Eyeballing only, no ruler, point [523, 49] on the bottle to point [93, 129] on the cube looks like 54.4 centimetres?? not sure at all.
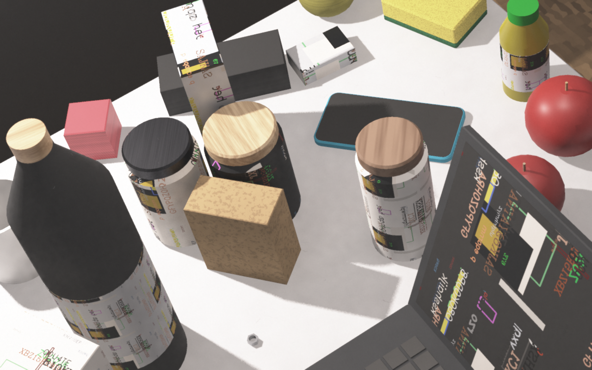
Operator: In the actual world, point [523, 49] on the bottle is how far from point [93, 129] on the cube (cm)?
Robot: 44.3
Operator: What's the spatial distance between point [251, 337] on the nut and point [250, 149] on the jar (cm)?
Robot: 17.3
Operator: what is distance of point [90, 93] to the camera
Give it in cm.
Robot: 160.7
